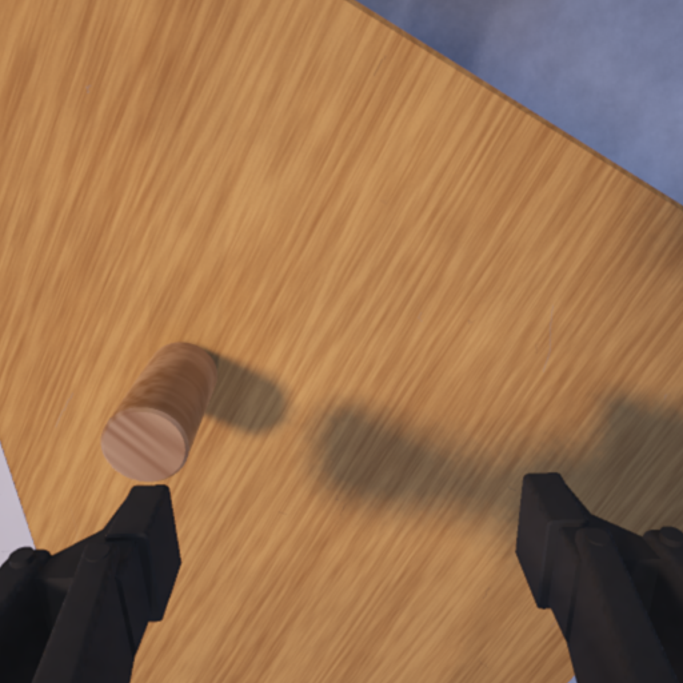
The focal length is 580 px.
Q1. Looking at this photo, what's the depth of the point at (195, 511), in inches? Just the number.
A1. 9.7

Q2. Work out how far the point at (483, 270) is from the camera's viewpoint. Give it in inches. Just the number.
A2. 8.3

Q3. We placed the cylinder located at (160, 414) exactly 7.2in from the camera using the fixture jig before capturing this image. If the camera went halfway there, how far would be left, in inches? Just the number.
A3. 3.6

